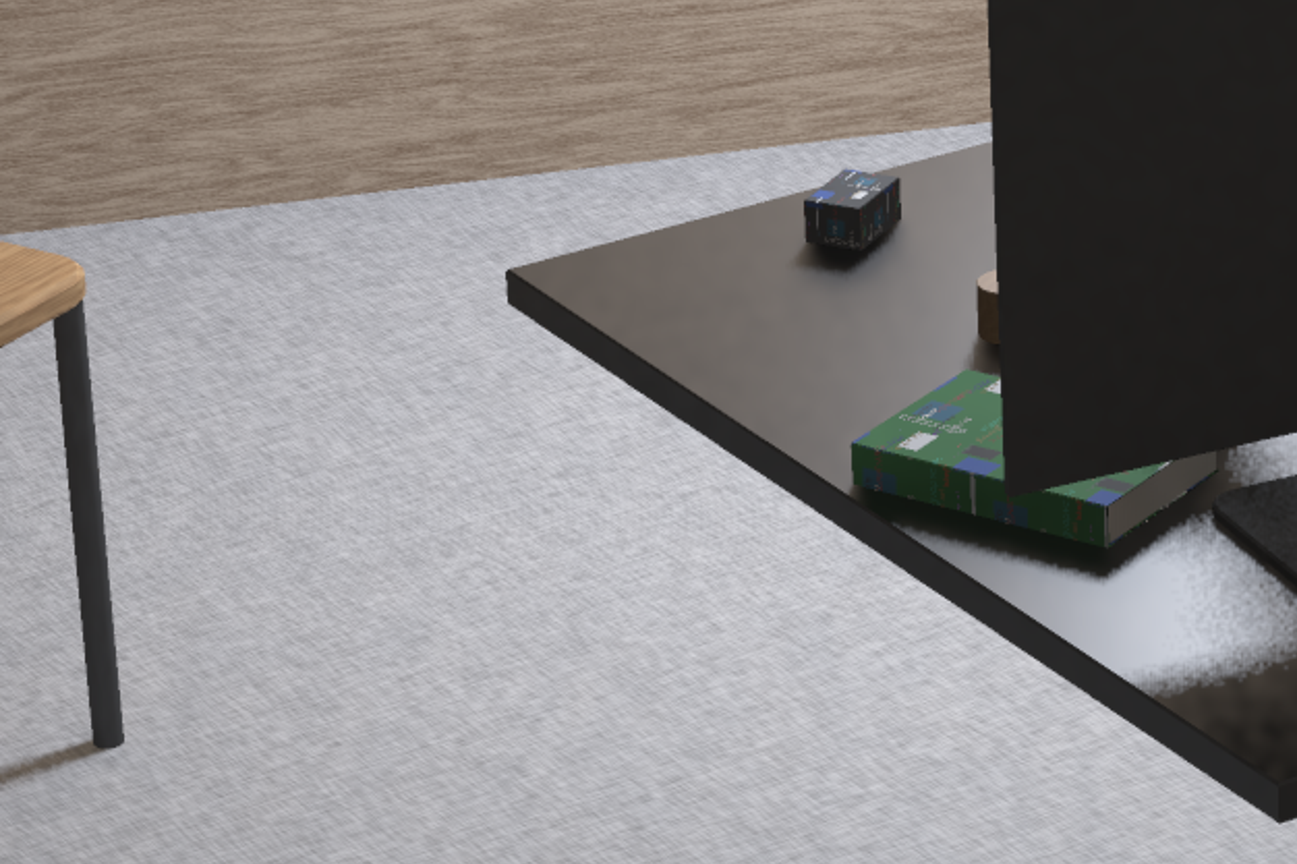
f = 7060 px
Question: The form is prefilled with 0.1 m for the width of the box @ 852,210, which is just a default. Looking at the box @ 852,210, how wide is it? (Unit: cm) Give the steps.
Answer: Distance ≈ 530.1 cm
Edges: (804, 210), (900, 210)
Apparent size = 900 - 804 = 96 px
Actual size = distance · apparent size / focal length = 530.1 · 96 / 7060 = 7.2 cm
